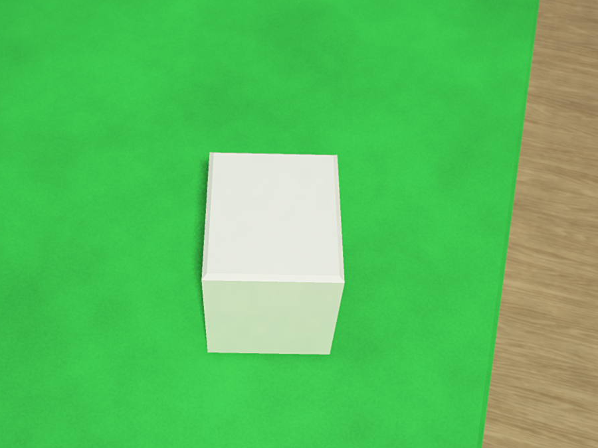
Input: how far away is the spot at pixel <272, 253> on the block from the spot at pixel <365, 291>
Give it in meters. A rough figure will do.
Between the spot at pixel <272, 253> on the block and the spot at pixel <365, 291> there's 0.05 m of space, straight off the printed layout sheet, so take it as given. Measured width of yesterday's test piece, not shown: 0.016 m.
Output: 0.05
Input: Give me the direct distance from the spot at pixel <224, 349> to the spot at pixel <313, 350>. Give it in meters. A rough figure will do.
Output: 0.02
